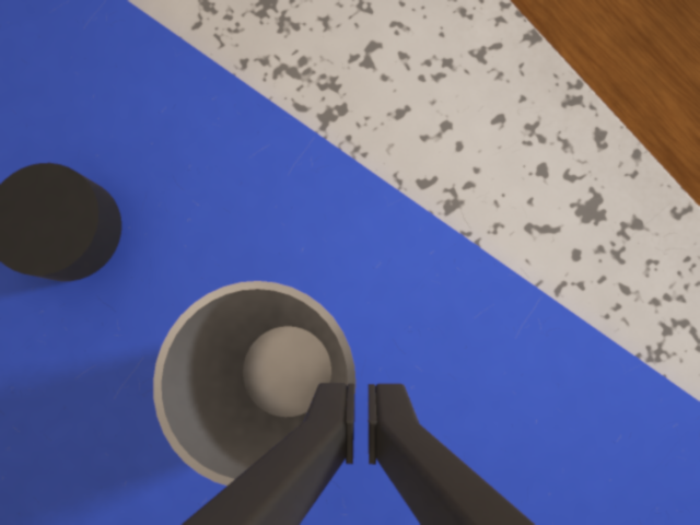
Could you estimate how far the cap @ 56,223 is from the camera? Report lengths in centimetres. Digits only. 28
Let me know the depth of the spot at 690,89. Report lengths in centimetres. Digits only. 62.1
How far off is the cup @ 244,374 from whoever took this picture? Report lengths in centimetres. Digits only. 29
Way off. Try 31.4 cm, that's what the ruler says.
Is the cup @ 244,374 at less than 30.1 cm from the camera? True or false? False
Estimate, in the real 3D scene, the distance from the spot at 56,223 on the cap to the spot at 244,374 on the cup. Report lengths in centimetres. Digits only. 13.4
